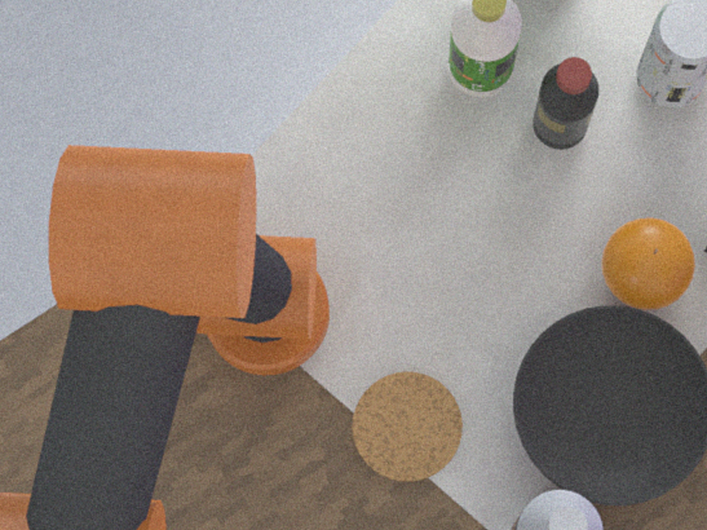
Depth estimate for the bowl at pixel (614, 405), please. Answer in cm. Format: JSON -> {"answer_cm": 145}
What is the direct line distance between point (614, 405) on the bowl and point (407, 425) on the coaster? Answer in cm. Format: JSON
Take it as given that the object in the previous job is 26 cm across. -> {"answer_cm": 19}
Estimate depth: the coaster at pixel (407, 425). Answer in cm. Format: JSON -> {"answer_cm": 145}
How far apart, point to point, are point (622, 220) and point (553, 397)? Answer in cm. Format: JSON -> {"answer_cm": 18}
